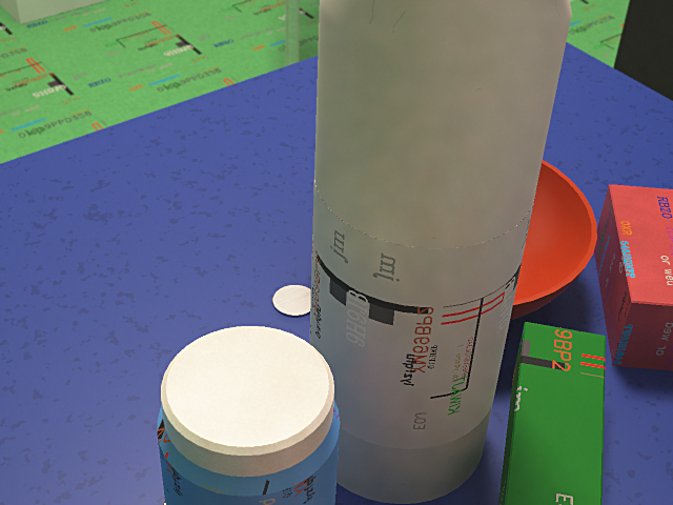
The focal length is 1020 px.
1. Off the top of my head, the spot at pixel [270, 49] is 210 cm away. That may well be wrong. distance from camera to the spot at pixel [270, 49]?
Its depth is about 266.4 cm.
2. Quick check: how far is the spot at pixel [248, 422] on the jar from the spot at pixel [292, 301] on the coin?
About 23.7 cm.
